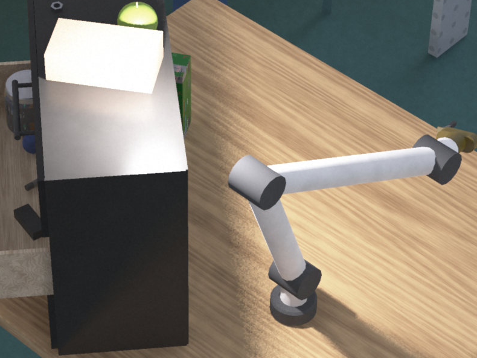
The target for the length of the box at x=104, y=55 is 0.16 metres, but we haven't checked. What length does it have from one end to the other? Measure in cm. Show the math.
Distance ≈ 310.8 cm
Edge pixels: (47, 47), (160, 62)
Apparent size = √((160 - 47)² + (62 - 47)²) = 114 px
Focal length ≈ 1870 px
Physical size = distance · apparent size / focal length = 310.8 · 114 / 1870 = 18.9 cm
